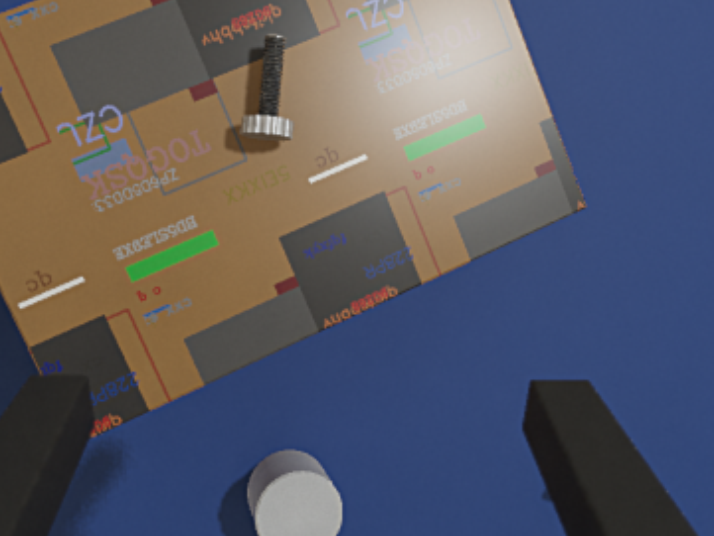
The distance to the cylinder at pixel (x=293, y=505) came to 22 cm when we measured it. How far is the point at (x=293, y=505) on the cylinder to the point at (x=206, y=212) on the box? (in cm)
Around 9.9 centimeters

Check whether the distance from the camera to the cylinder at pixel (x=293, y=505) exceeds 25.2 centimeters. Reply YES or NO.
NO

